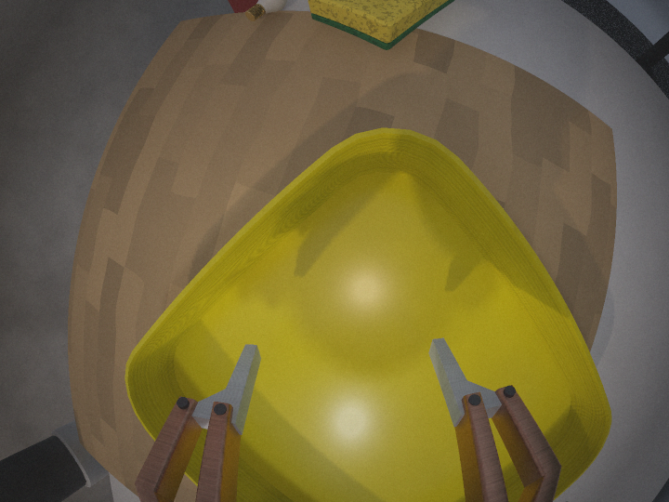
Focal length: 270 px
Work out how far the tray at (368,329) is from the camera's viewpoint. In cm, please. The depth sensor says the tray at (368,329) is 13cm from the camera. 13cm.
